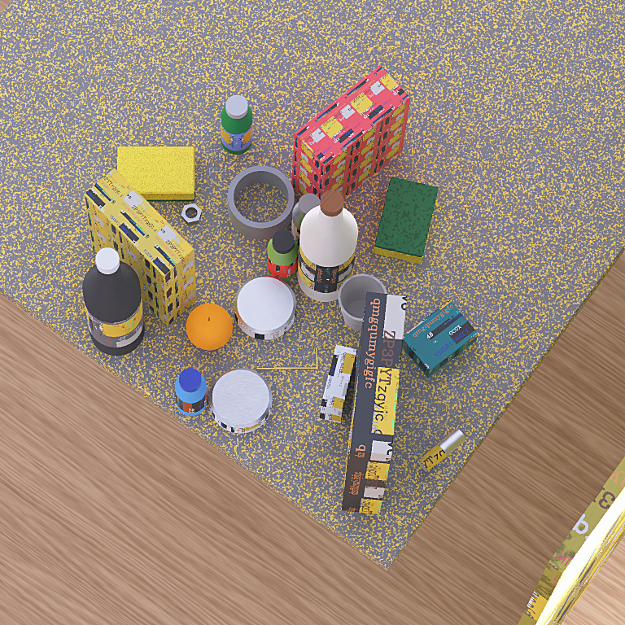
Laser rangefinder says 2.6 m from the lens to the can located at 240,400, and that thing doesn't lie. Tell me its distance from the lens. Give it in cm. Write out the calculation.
Distance from the camera ≈ 260.0 cm, as given
So the depth is 260.0 cm.
